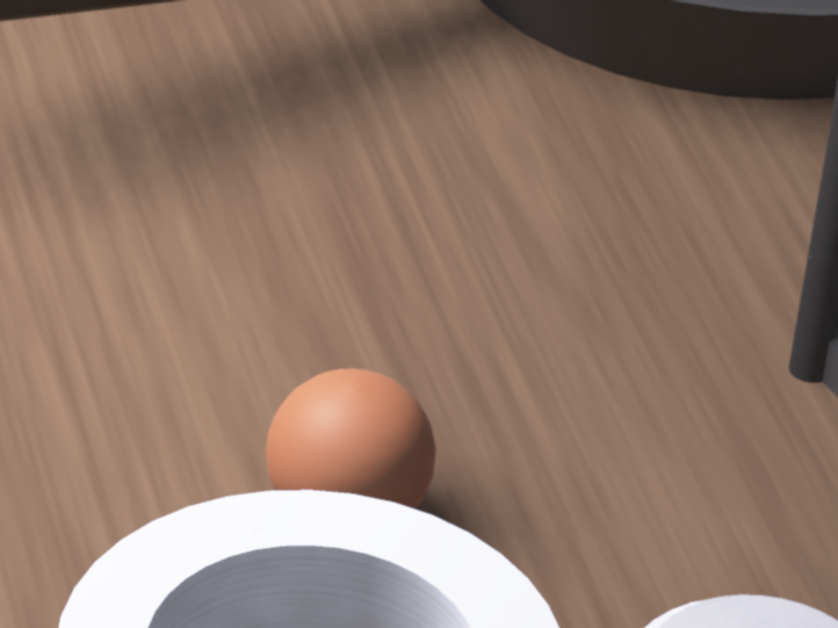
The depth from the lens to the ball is 34.8in.
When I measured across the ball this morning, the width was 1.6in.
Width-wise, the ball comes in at 1.6in.
